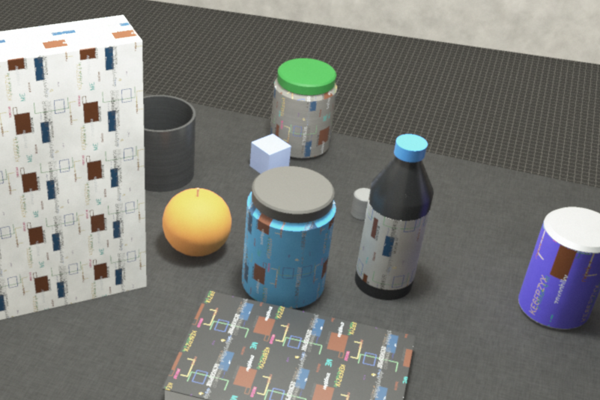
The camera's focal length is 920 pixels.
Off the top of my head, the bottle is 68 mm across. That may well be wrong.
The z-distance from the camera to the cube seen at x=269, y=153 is 1139 mm.
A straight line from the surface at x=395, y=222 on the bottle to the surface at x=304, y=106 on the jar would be 277 mm long.
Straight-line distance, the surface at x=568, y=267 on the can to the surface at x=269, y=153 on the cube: 392 mm.
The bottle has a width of 62 mm.
